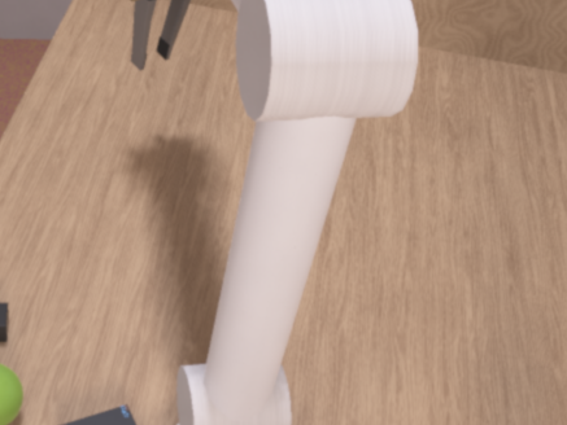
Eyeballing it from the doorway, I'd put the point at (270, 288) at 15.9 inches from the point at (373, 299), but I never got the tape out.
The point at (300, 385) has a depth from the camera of 42.2 inches.
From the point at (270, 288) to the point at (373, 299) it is 19 inches.
